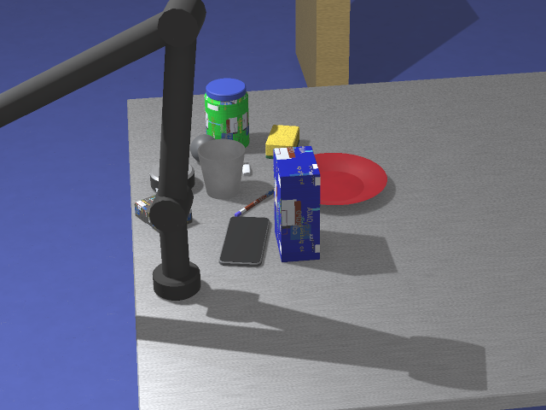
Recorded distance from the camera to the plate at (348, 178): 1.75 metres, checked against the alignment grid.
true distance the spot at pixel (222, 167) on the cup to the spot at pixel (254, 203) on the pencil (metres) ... 0.07
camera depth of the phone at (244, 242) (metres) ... 1.6
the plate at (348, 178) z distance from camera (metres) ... 1.75
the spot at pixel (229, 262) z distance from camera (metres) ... 1.56
